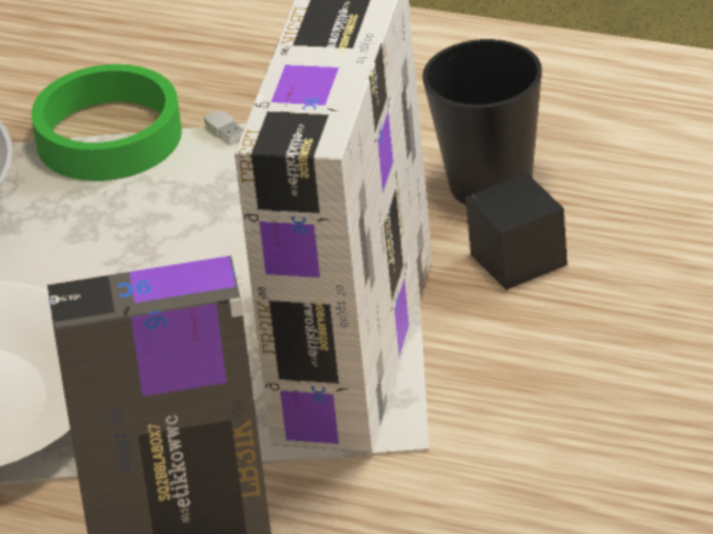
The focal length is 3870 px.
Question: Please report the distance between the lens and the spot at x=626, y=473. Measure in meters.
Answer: 2.11 meters

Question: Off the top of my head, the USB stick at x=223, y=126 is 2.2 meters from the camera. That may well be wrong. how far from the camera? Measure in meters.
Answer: 2.38 meters

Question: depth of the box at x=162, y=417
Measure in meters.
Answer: 2.01 meters

